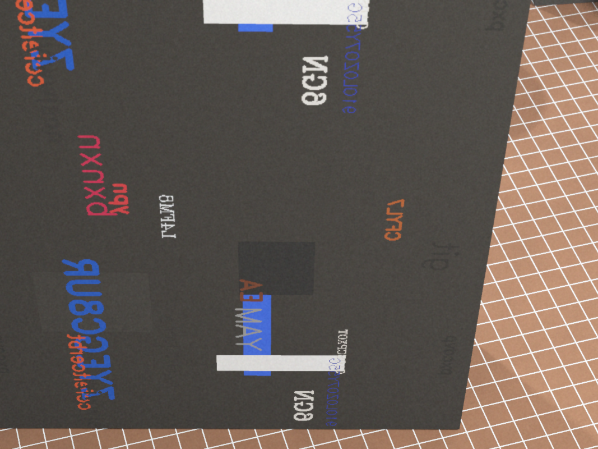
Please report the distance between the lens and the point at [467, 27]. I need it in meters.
0.463 m
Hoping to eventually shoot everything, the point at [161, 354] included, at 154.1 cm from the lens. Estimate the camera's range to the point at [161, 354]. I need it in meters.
0.583 m
